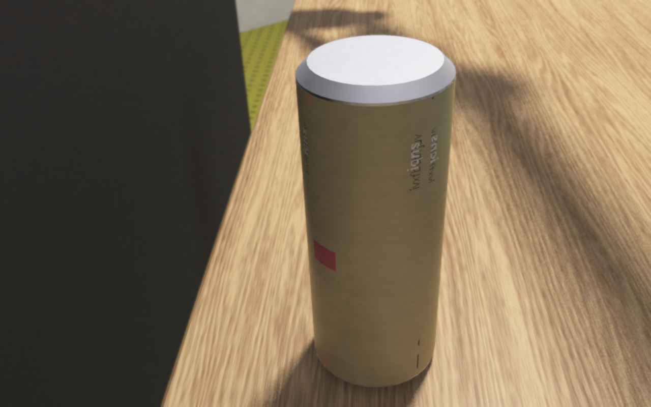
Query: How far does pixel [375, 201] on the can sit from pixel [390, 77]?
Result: The distance from pixel [375, 201] on the can to pixel [390, 77] is 1.6 in.
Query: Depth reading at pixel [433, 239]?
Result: The range from the camera to pixel [433, 239] is 8.9 in.
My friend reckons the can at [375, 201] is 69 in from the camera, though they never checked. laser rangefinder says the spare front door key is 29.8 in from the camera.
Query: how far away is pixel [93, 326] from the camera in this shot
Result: Pixel [93, 326] sits 18.7 in from the camera.
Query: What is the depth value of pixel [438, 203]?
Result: Pixel [438, 203] sits 8.7 in from the camera.
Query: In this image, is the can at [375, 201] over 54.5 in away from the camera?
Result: No.
